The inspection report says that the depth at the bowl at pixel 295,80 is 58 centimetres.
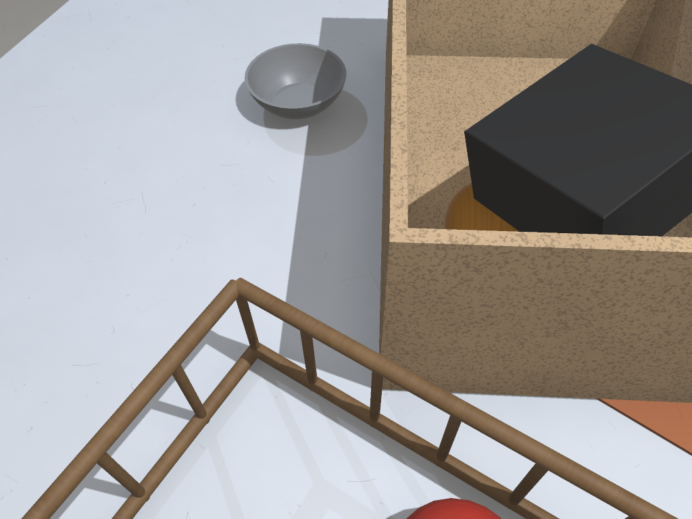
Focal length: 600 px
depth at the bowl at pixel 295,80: 58 centimetres
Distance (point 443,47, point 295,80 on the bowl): 14.9 centimetres
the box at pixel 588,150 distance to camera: 32.3 centimetres
